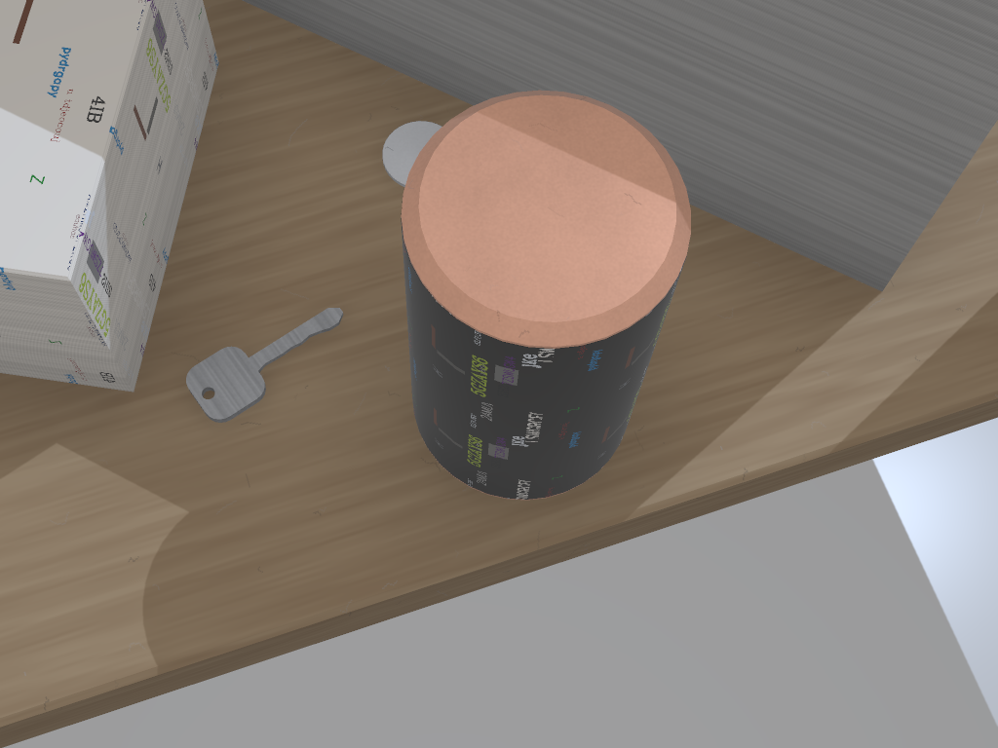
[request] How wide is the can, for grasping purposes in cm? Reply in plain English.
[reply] I'd estimate 6.5 cm.
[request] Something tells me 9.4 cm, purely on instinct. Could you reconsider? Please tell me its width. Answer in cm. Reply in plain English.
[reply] Around 6.5 cm across.
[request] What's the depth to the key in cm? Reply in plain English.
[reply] The key sits about 42.2 cm away.
